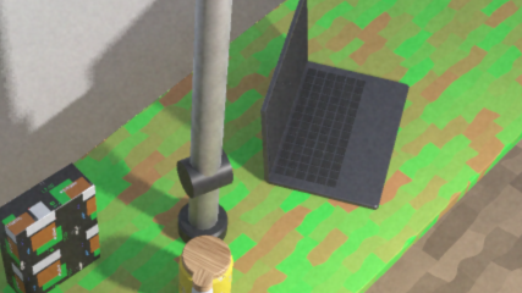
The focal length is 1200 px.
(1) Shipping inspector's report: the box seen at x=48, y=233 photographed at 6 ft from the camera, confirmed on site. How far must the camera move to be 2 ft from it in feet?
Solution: That comes to 4 ft.
